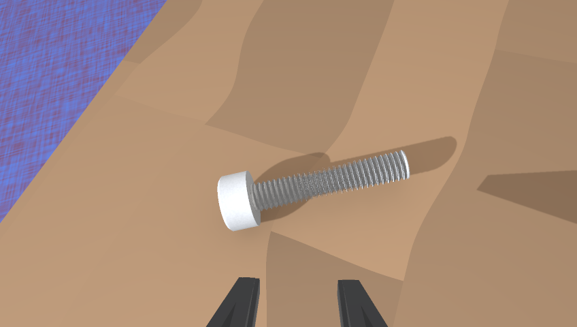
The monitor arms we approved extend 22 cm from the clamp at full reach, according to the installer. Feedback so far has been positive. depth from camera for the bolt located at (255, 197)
Approximately 17.2 cm
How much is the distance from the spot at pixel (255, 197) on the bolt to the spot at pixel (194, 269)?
Approximately 3.9 cm
